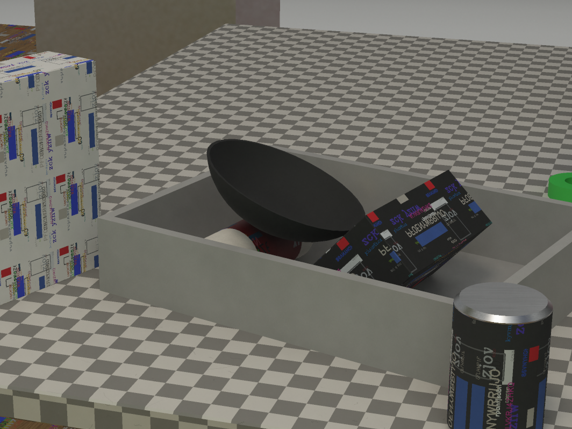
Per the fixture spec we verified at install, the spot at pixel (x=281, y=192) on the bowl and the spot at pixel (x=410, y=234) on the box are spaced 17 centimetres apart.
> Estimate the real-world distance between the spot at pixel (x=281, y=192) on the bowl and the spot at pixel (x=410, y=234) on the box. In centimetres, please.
17 centimetres.
